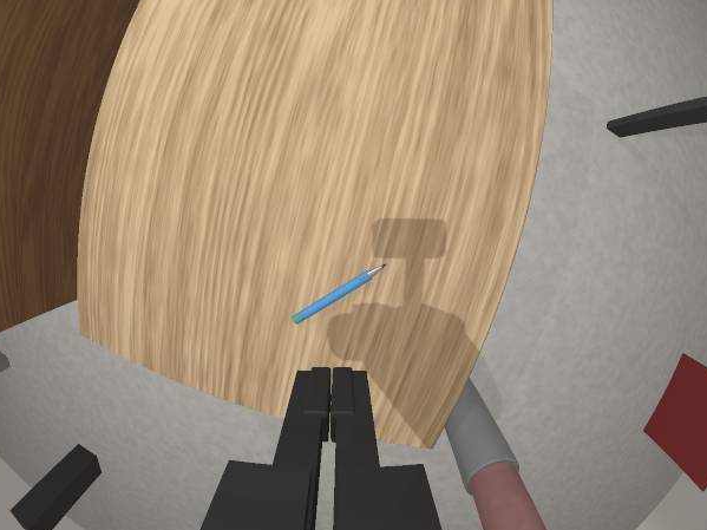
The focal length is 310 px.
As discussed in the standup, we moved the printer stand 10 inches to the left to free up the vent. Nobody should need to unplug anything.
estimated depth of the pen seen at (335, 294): 12.8 inches
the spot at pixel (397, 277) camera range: 13 inches
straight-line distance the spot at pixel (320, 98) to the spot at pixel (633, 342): 80.3 inches
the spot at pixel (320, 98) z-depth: 11.7 inches
